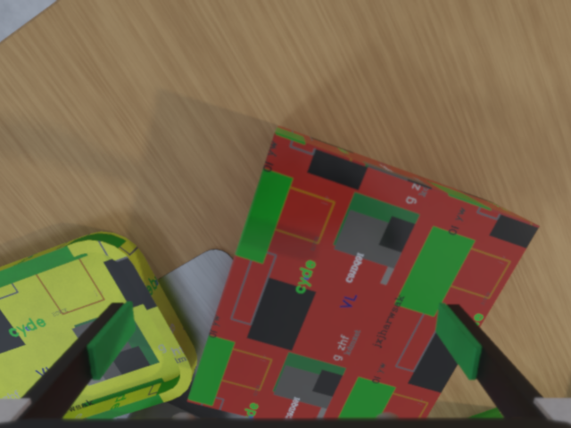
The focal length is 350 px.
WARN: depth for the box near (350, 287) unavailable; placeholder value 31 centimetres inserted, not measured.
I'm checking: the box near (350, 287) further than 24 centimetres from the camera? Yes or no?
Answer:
no
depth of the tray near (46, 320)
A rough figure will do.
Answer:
21 centimetres
